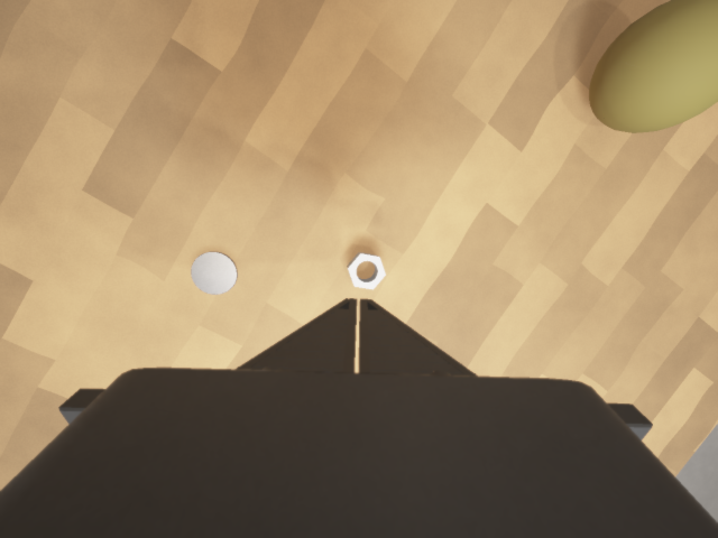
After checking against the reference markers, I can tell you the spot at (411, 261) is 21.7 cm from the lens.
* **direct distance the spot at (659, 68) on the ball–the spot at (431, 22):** 14.3 cm
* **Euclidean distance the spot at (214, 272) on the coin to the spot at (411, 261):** 15.1 cm
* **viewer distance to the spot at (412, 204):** 21 cm
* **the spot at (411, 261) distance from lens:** 21.7 cm
